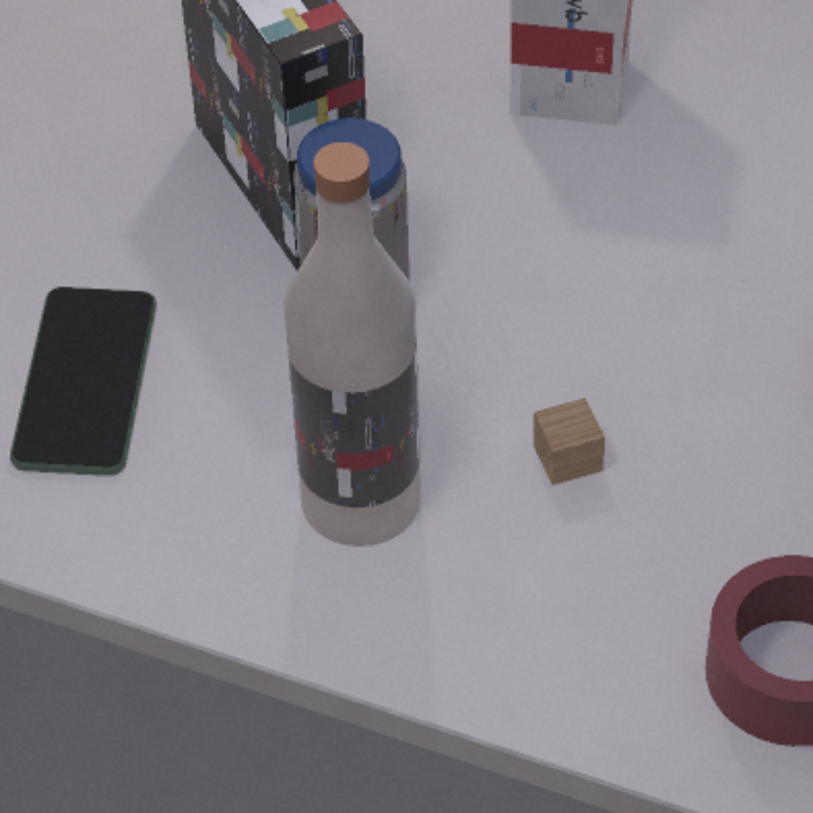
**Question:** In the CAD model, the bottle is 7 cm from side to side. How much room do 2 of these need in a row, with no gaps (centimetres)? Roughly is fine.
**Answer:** 14 cm

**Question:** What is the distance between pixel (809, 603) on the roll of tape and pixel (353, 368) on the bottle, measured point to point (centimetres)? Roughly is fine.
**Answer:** 30 cm

